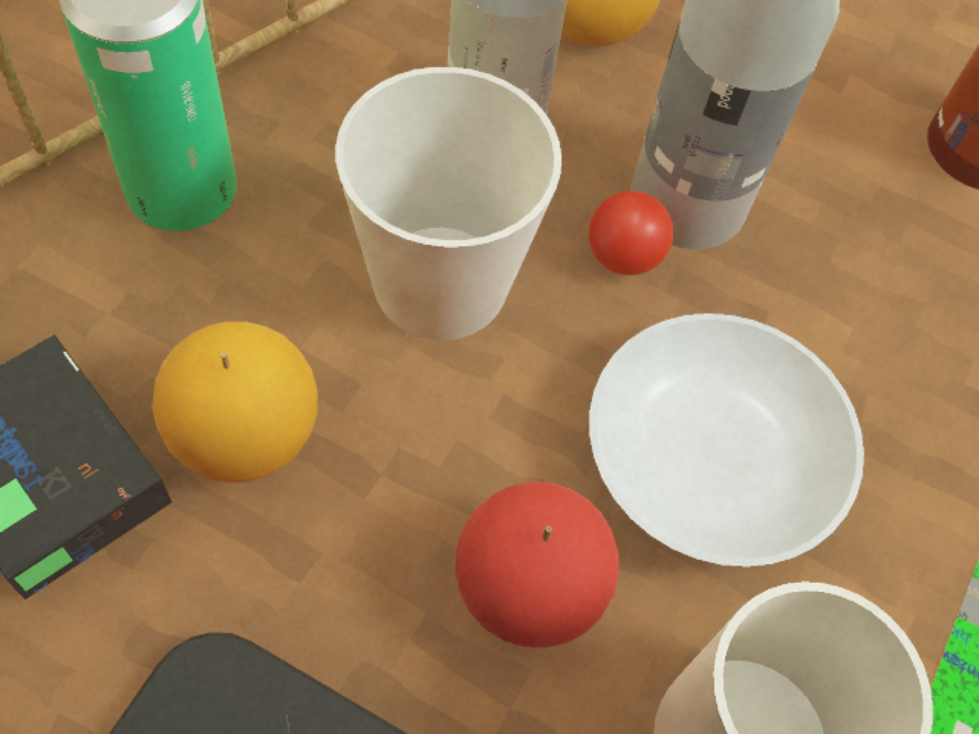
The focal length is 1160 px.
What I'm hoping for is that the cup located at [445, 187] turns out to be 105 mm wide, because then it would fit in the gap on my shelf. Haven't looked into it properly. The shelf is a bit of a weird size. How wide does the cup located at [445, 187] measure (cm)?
8.6 centimeters

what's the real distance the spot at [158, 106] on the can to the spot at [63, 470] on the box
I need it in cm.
15.2 centimeters

